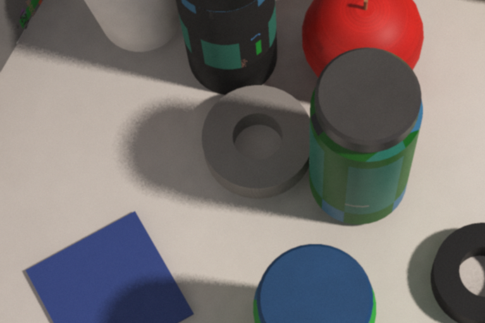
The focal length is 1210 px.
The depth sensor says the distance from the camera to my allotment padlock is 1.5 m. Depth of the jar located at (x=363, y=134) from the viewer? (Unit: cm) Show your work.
Real size ≈ 6.0 cm
Opposite edges: (310, 134), (417, 136)
Apparent size = √((417 − 310)² + (136 − 134)²) = 107 px
Distance from the camera = focal length × real size ÷ apparent size = 1210 × 6.0 ÷ 107 = 67.9 cm
